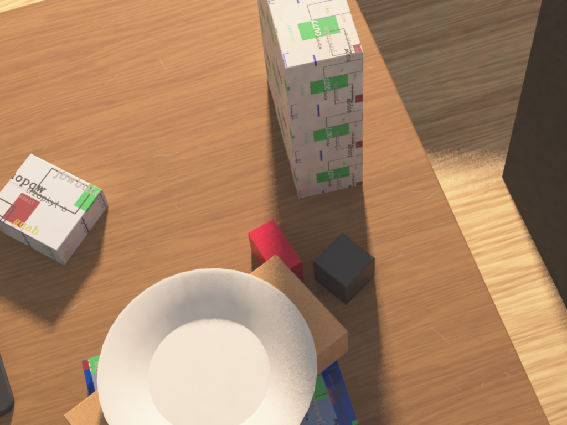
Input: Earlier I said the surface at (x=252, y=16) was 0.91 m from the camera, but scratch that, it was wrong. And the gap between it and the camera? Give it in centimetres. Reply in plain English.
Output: Measured from the camera, the surface at (x=252, y=16) is 113.2 cm away.
